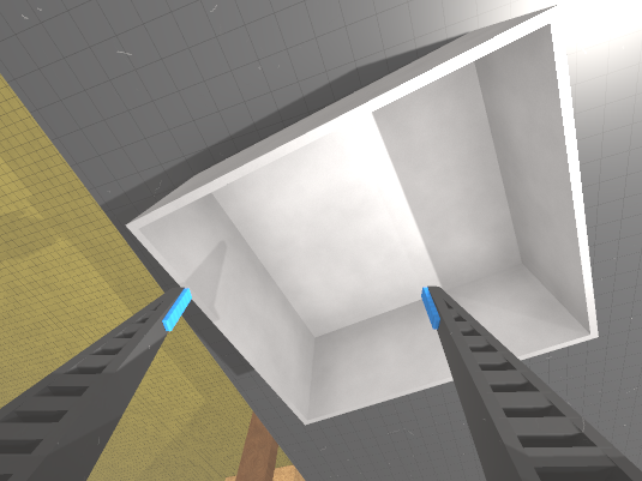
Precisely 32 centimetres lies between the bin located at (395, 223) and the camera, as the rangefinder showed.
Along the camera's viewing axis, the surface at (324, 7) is 24 centimetres out.
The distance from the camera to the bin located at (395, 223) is 32 centimetres.
